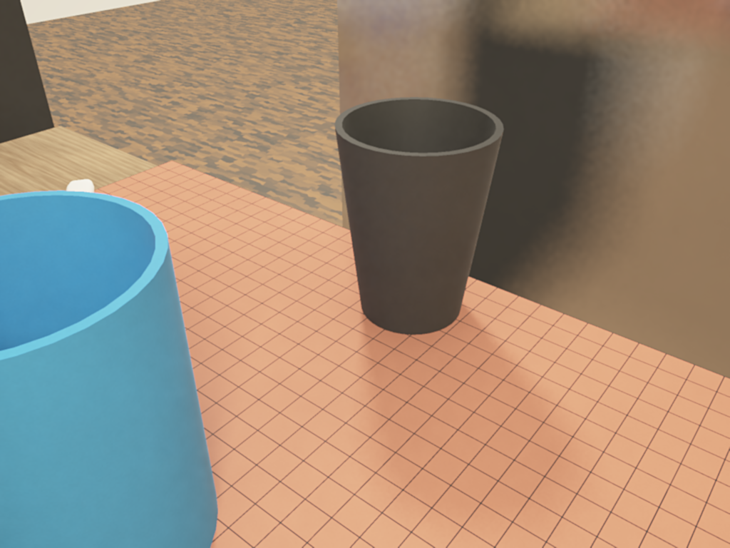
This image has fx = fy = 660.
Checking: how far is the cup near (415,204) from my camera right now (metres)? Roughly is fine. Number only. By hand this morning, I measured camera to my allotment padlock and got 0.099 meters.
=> 0.25
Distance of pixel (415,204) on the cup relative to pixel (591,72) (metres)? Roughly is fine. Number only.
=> 0.42
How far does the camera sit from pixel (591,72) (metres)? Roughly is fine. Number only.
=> 0.59
